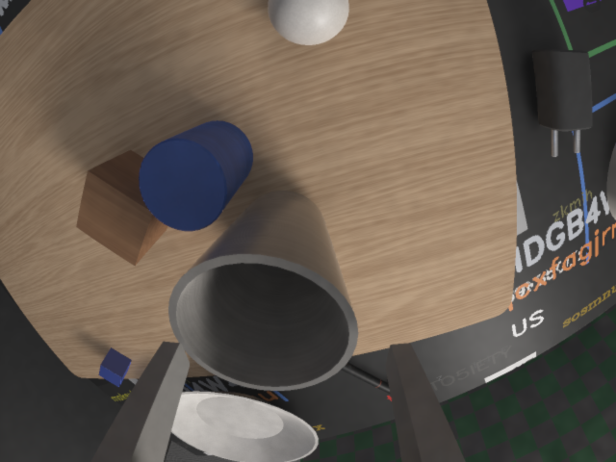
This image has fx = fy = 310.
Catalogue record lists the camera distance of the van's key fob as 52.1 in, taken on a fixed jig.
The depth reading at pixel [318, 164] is 6.1 in.
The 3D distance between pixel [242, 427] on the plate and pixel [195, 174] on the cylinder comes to 11.1 in.
